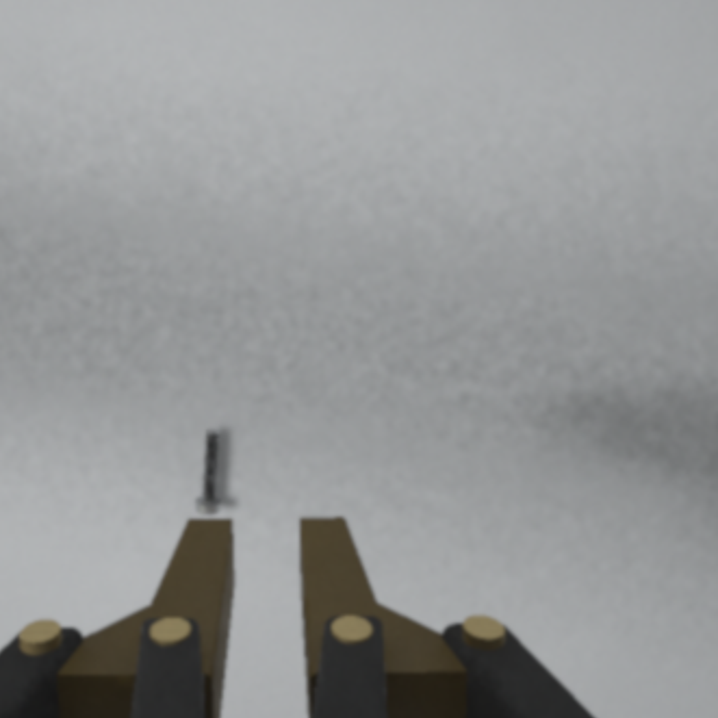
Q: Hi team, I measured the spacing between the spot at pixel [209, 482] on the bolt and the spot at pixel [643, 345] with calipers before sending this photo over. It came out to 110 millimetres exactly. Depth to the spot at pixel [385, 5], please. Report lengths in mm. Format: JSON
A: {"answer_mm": 157}
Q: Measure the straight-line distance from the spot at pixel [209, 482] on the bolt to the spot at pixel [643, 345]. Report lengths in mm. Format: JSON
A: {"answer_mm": 110}
